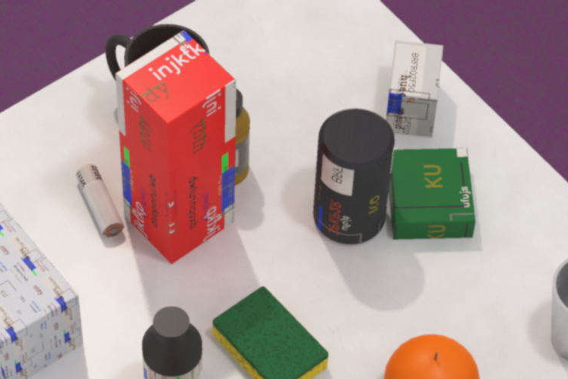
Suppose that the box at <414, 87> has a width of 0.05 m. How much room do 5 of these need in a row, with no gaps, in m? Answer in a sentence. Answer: It works out to 0.25 m.
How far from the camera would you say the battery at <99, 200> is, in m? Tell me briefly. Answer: 2.14 m from the camera.
